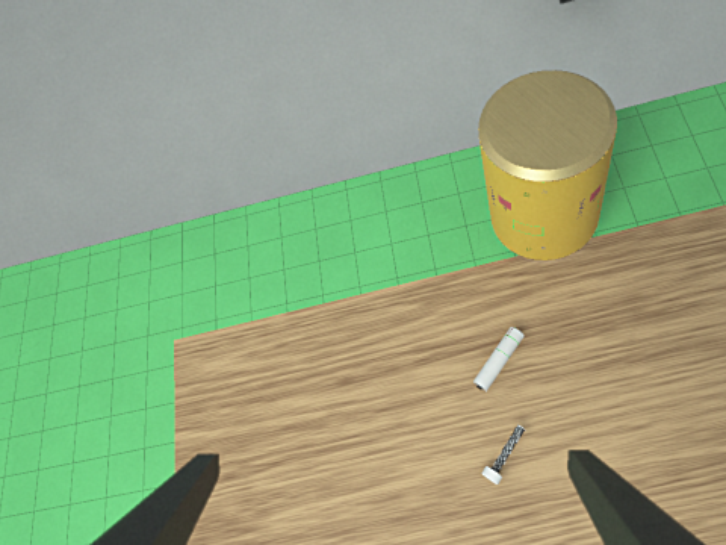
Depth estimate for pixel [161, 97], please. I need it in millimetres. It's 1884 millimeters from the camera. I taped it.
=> 1884 millimeters.
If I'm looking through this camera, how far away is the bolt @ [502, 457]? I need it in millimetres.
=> Approximately 352 millimeters.
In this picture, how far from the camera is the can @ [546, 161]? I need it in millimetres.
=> Approximately 309 millimeters.
